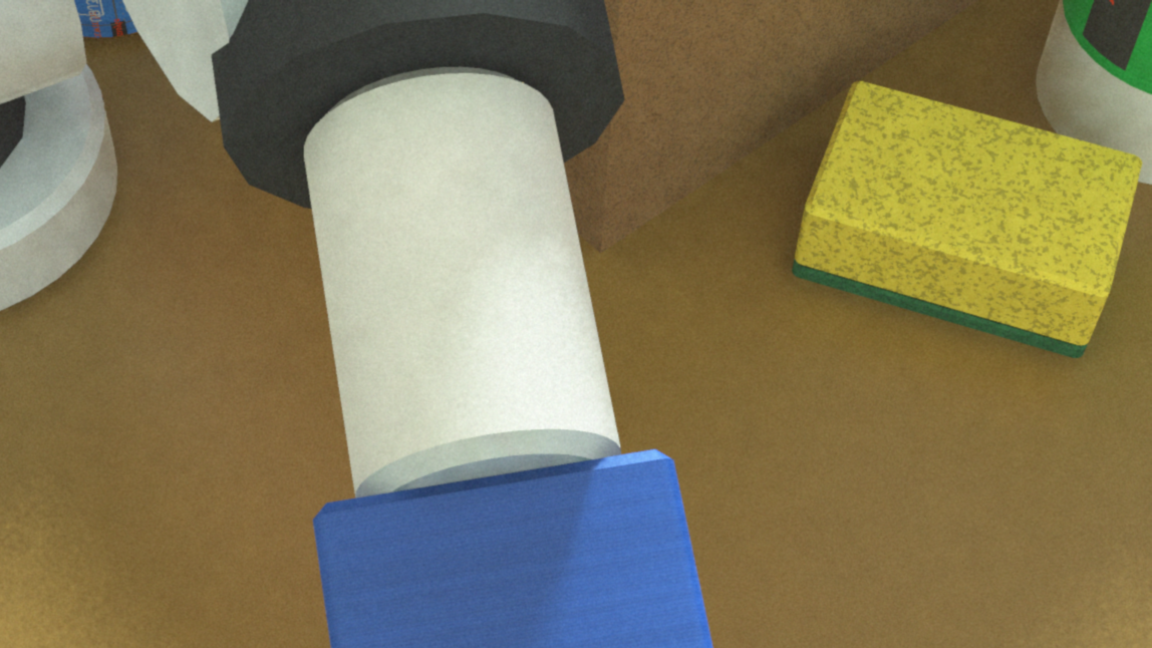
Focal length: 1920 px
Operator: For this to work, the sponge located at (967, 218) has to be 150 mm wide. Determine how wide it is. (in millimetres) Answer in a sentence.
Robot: The true width of the sponge located at (967, 218) is 98 mm.
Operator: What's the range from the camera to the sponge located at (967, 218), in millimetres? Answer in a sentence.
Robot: Relative to the camera, the sponge located at (967, 218) sits at a depth of 615 mm.
